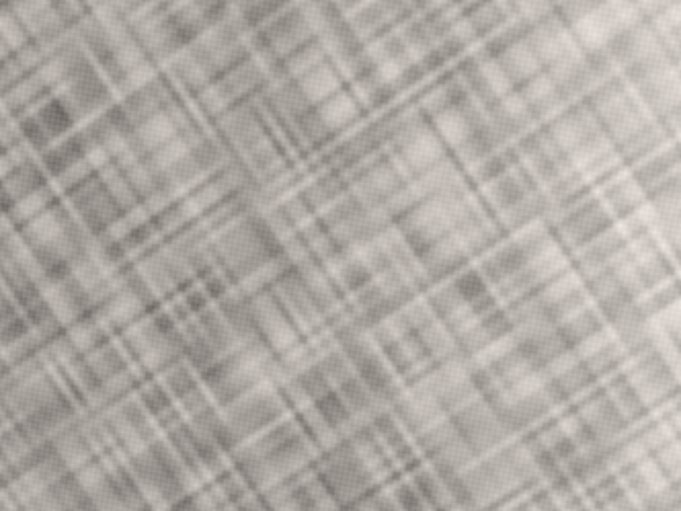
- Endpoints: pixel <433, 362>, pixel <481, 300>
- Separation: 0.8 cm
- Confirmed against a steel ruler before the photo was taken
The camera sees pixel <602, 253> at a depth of 17 cm.
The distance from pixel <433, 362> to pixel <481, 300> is 0.8 cm.
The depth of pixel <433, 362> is 17.1 cm.
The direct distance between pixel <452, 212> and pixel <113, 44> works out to 3.9 cm.
